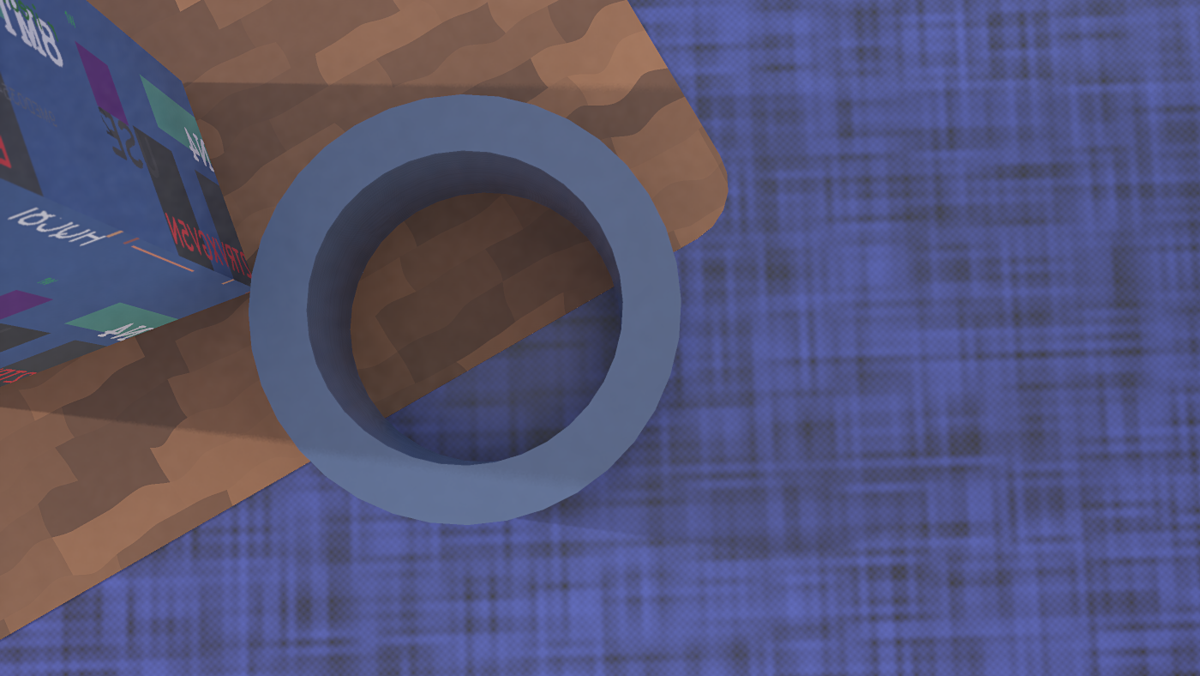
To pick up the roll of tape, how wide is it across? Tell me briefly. The roll of tape measures 4.1 inches across.
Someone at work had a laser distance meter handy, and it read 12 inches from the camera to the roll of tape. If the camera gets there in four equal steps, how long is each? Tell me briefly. That would be 3 inches.
